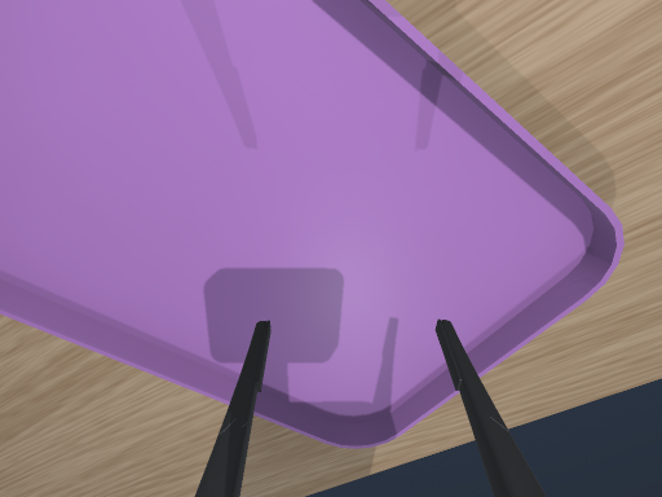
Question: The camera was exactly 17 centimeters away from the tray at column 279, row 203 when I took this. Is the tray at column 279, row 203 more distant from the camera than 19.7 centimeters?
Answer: no

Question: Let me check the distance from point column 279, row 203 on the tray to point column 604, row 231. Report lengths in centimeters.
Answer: around 15.5 centimeters

